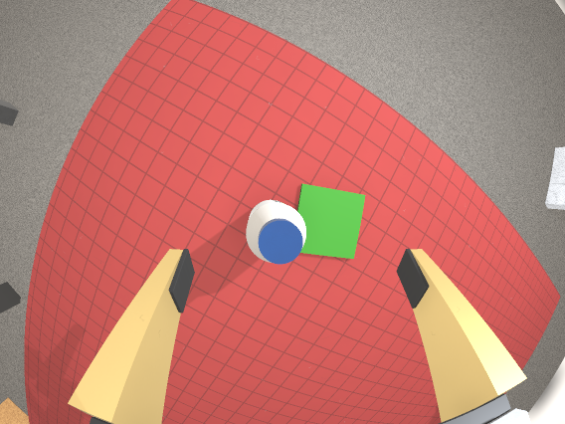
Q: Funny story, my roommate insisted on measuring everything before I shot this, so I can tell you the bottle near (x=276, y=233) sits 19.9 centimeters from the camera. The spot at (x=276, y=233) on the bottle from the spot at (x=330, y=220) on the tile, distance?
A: I get 15.7 centimeters.
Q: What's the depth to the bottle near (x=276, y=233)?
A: No need to estimate: it's 19.9 centimeters.
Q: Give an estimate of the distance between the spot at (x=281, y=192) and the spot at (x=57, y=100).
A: 152.6 centimeters
